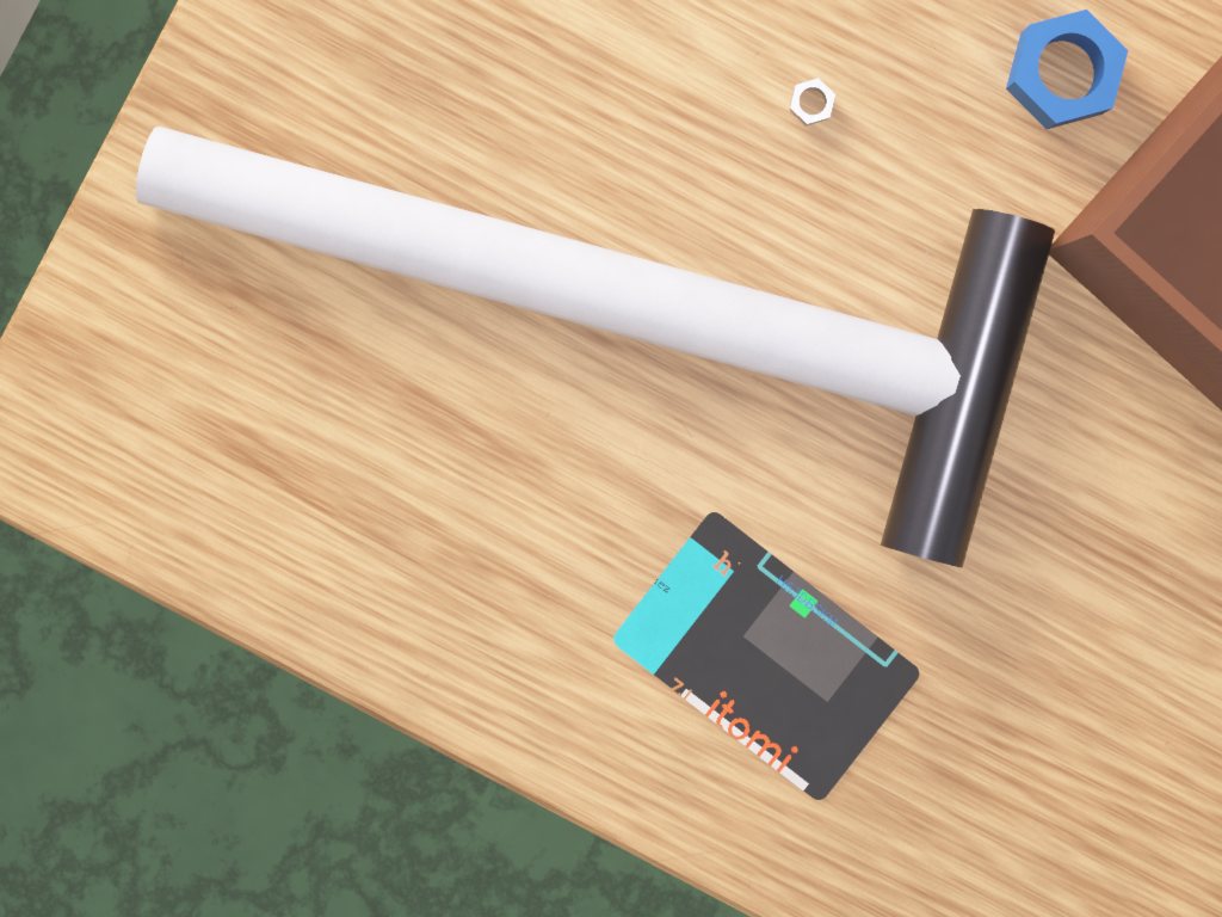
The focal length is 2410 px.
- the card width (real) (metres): 0.05
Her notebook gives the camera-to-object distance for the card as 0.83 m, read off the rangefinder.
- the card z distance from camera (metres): 0.83
